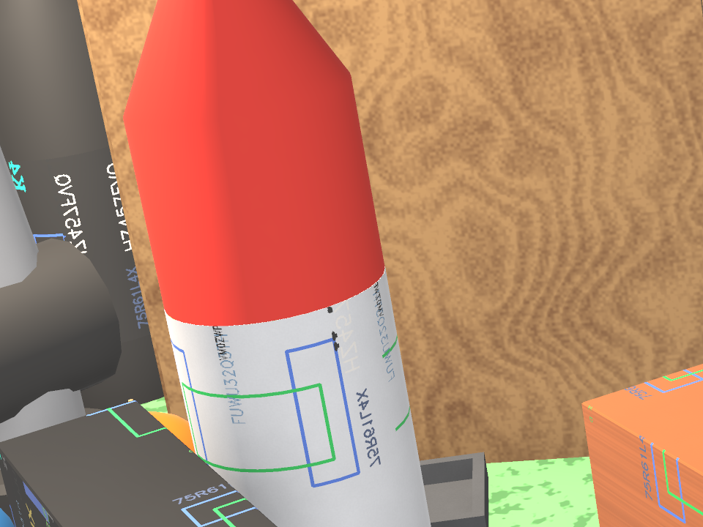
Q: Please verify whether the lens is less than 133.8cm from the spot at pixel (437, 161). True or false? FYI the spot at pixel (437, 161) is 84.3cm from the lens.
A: True.
